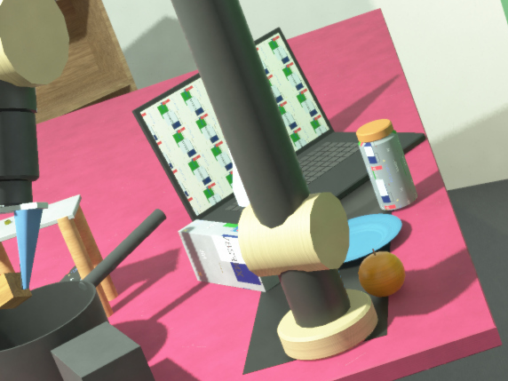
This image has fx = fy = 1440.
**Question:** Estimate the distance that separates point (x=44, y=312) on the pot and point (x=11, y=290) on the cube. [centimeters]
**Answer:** 76

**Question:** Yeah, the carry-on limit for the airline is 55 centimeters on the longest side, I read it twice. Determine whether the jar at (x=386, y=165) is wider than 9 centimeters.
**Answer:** No

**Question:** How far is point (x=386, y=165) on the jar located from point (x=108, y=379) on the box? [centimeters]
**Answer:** 59

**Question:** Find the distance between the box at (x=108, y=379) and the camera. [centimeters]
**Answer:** 184

